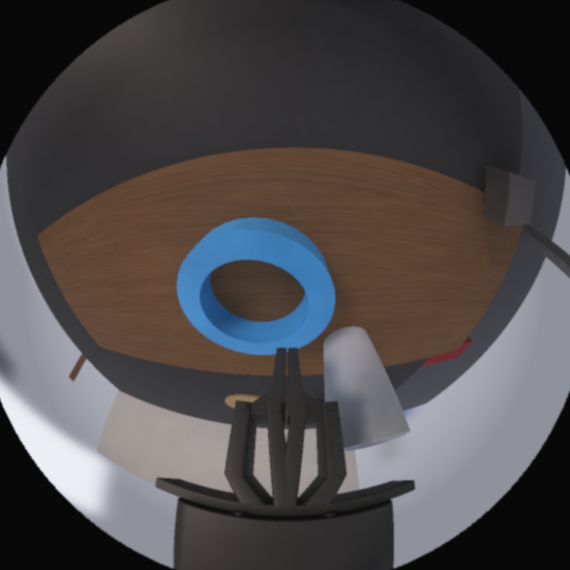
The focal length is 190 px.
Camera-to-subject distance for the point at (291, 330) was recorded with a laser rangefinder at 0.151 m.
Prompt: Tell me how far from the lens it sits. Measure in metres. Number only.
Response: 0.151

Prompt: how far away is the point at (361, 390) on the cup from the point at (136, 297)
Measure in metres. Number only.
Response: 0.229

